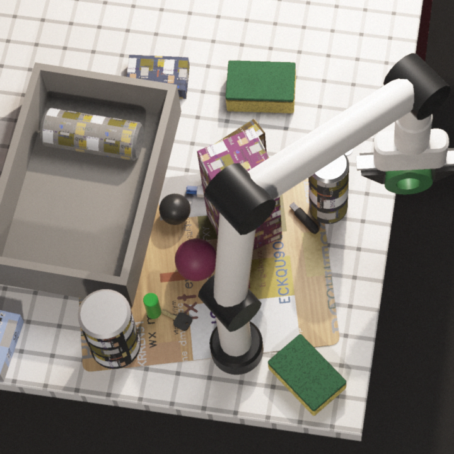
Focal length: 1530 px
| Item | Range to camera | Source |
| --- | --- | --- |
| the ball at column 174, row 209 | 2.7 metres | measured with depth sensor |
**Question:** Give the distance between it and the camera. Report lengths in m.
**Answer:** 2.7 metres.

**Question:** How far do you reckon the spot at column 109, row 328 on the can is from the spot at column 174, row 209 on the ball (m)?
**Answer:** About 0.3 metres.

